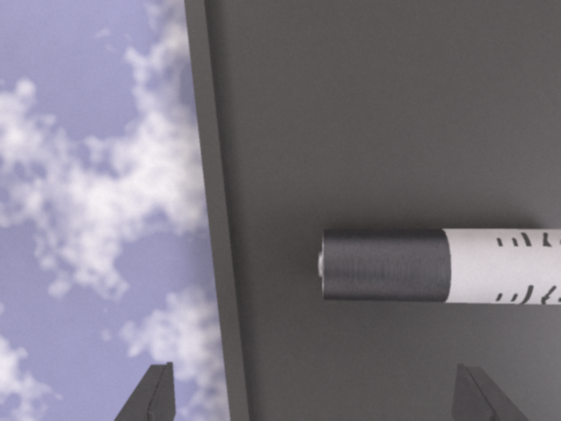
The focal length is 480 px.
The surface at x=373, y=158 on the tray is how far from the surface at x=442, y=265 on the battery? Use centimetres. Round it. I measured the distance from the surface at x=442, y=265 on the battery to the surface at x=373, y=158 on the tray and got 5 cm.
5
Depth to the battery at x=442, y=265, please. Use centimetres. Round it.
16
